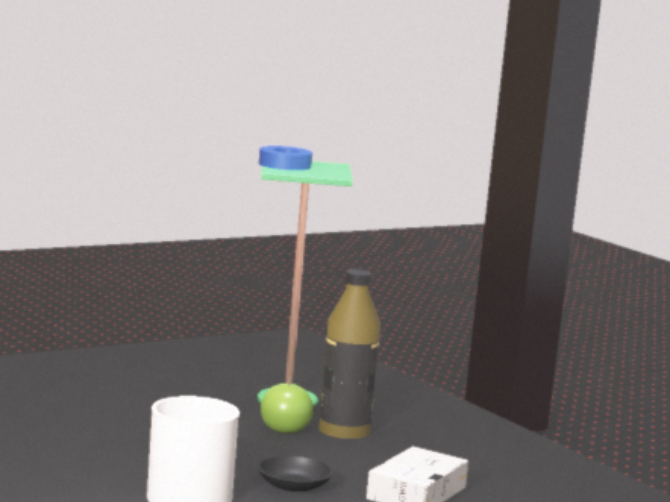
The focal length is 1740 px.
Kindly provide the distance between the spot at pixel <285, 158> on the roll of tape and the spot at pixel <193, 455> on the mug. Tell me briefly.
Somewhere around 1.5 feet.
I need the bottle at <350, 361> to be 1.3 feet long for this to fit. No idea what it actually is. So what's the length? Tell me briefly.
I'd say 0.7 feet.
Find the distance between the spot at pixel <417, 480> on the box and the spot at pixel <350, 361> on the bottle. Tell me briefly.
Roughly 0.8 feet.
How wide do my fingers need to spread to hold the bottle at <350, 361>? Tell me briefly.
Something like 0.2 feet.
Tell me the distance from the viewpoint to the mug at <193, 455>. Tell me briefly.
I'd say 5.9 feet.
